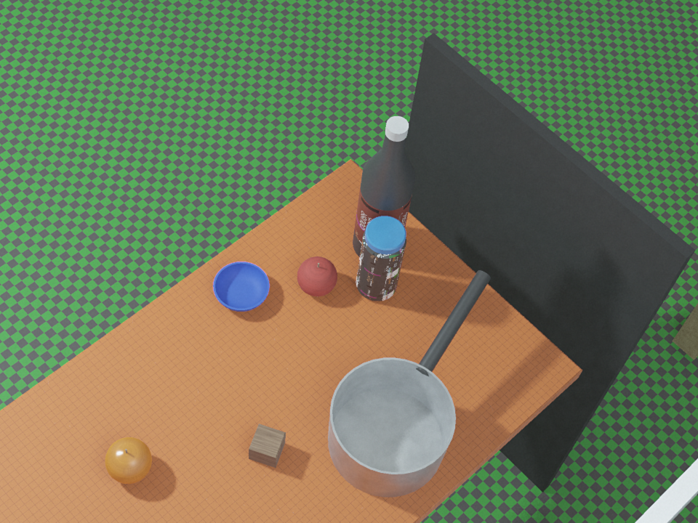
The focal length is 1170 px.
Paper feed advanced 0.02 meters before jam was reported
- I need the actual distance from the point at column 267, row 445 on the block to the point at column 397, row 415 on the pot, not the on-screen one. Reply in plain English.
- About 0.2 meters.
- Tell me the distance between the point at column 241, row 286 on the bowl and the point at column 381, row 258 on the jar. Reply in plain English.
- It comes to 0.24 meters.
